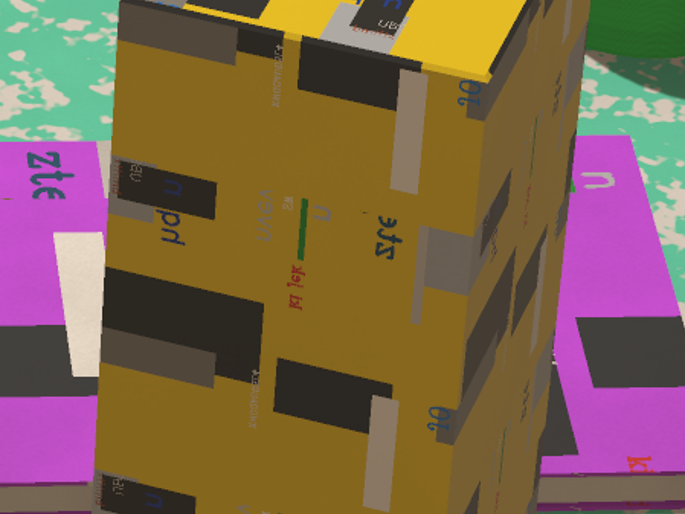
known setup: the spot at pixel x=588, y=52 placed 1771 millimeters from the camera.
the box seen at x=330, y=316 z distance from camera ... 1360 millimeters
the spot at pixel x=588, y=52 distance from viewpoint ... 1771 millimeters
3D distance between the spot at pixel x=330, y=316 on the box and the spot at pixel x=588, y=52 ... 424 millimeters
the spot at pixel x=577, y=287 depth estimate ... 1648 millimeters
